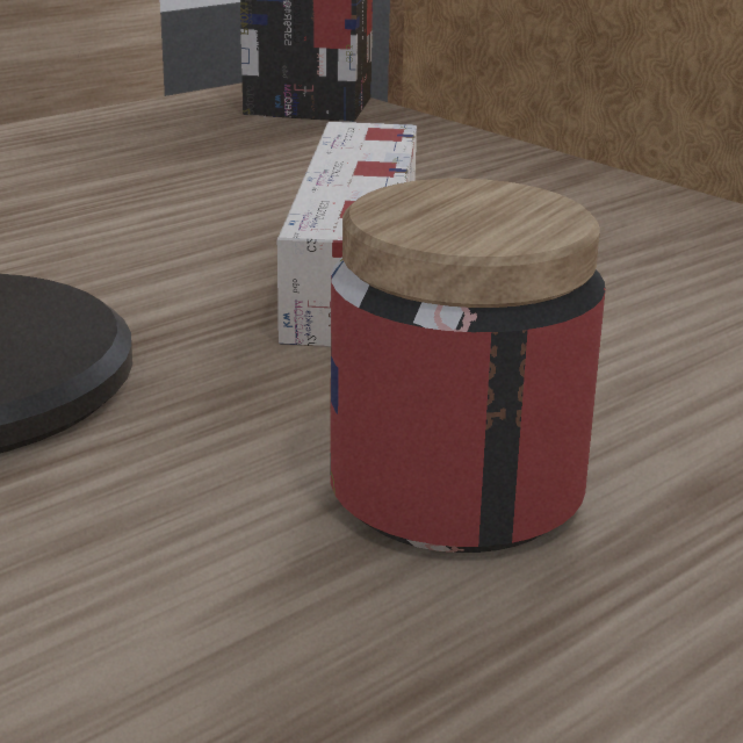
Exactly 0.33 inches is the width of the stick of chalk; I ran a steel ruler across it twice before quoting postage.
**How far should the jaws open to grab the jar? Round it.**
The width of the jar is 3 inches.

